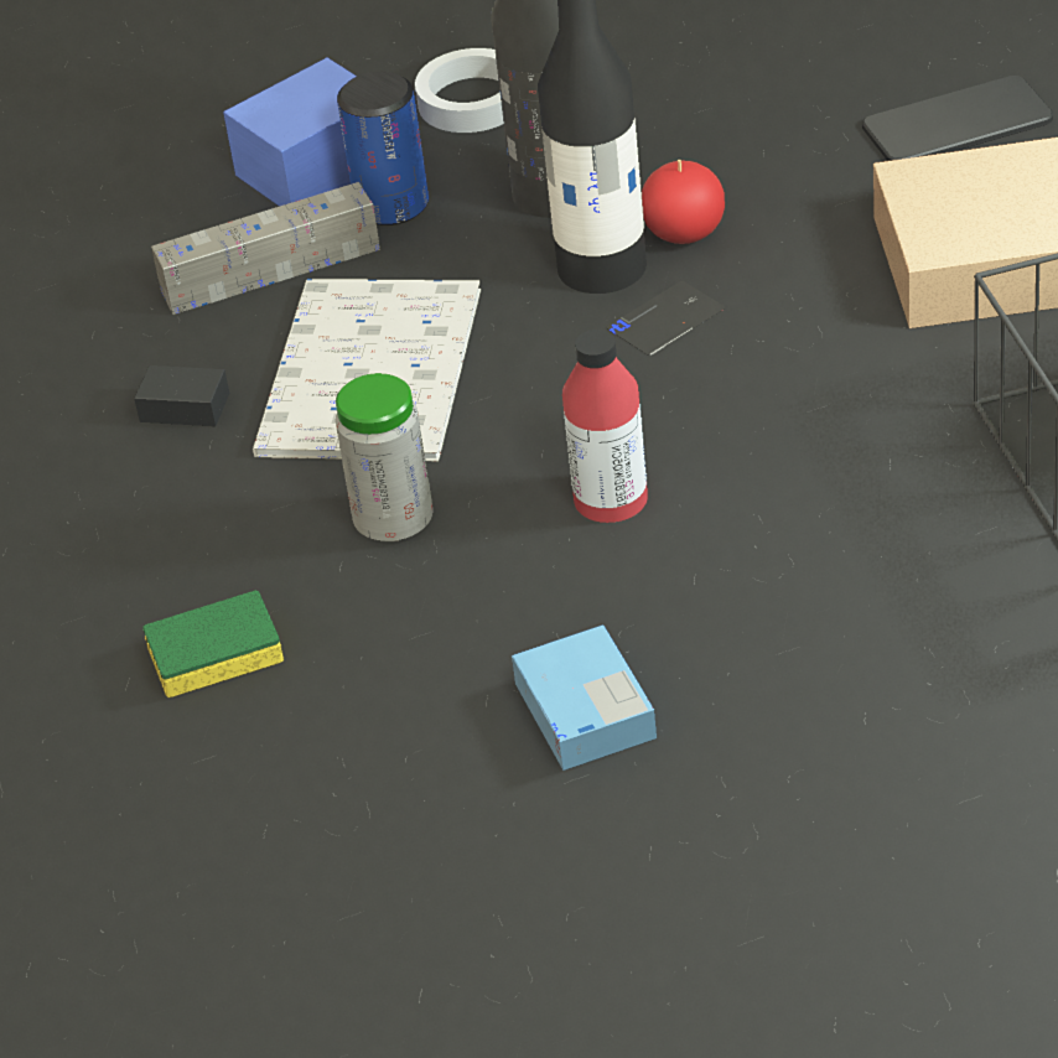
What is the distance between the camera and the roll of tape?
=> approx. 9.1 ft
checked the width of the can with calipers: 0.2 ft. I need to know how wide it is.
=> 0.2 ft
